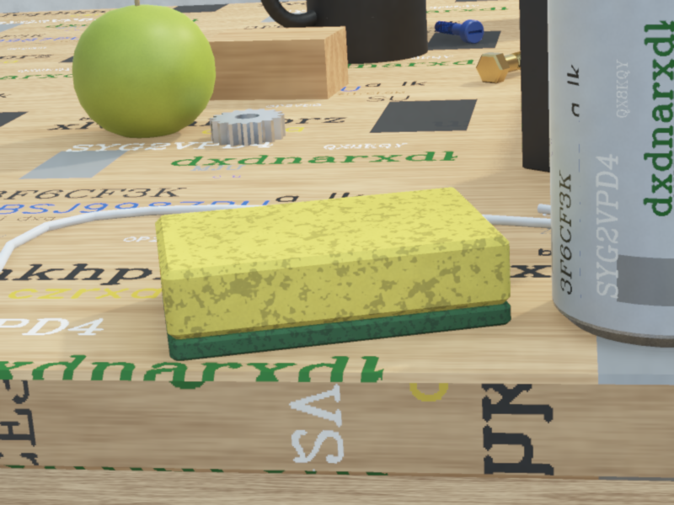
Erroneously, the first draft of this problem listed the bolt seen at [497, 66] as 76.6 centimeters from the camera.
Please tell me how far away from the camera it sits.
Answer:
It's 74.4 centimeters away.
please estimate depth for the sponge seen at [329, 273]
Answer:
37.5 centimeters.
